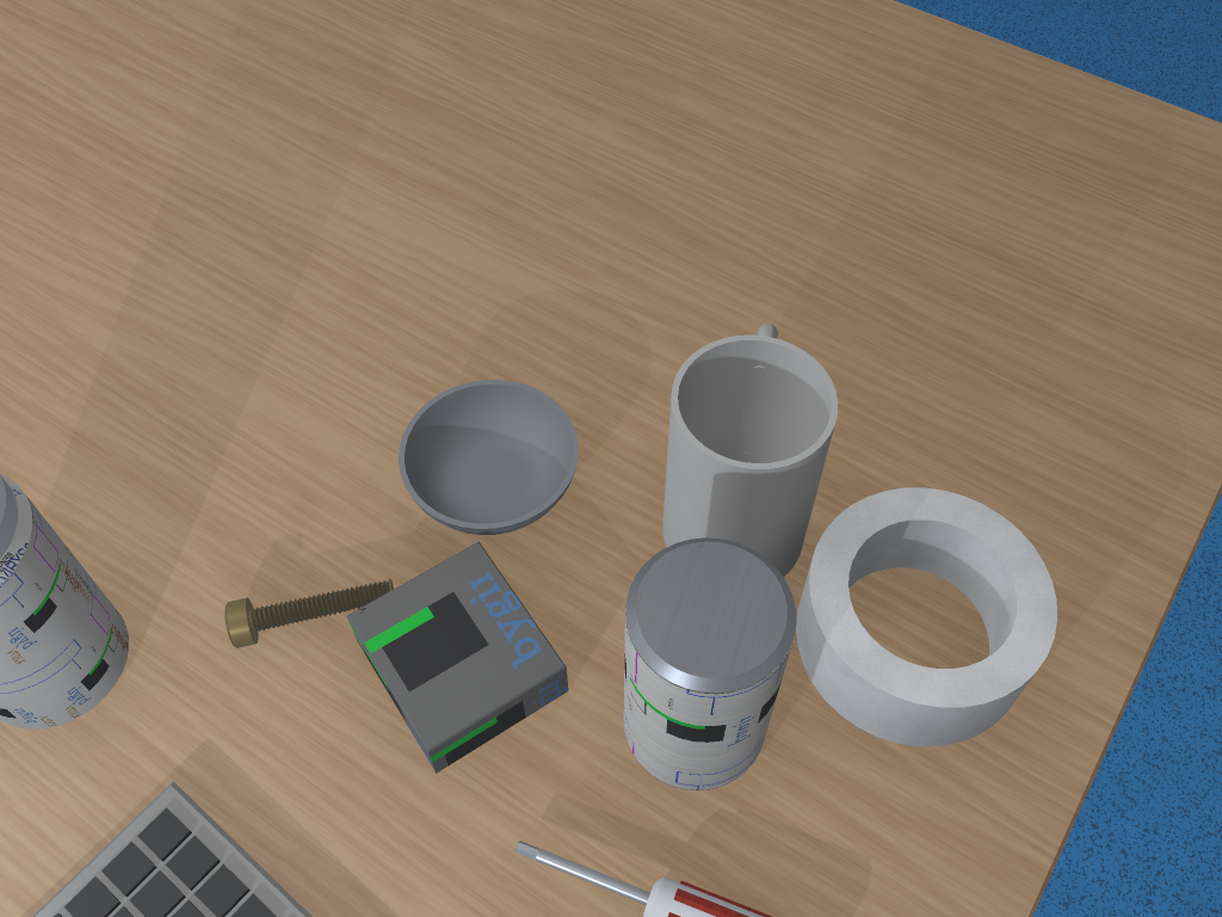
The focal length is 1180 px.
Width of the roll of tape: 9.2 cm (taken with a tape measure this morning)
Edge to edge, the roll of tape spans 9.2 cm.
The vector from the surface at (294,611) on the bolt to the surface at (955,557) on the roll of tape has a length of 27.5 cm.
